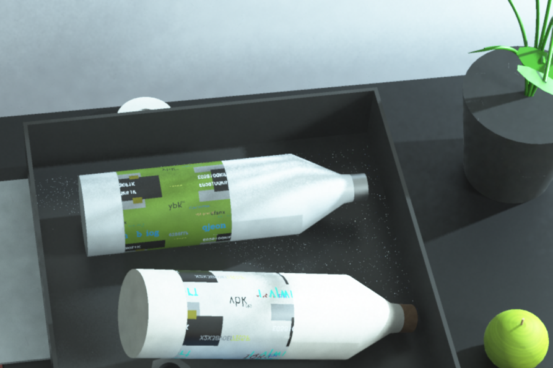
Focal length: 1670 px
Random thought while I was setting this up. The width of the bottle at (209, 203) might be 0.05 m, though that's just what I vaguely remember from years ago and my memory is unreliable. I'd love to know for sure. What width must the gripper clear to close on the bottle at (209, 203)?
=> 0.09 m
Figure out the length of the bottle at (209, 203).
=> 0.32 m
